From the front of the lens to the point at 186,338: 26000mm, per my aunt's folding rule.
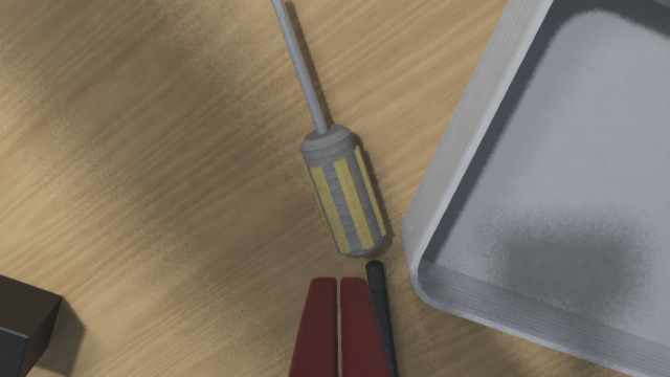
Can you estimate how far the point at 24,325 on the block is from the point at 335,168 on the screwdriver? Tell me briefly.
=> 153mm
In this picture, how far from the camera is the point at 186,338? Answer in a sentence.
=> About 279mm, going by the photo. Is 26000mm a typo?
